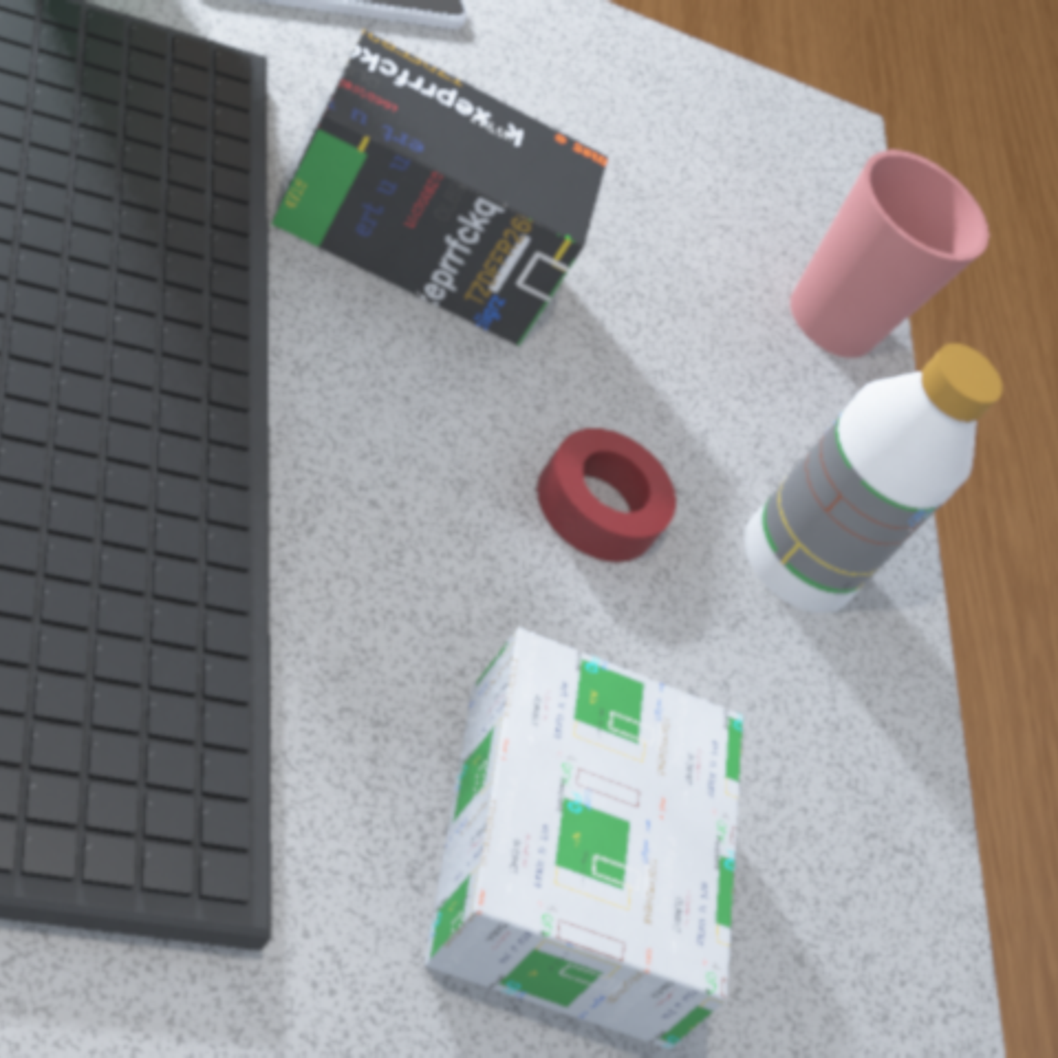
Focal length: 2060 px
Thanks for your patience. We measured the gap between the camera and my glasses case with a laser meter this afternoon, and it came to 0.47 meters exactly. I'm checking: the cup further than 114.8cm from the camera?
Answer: No
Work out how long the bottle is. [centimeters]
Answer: Roughly 13.8cm
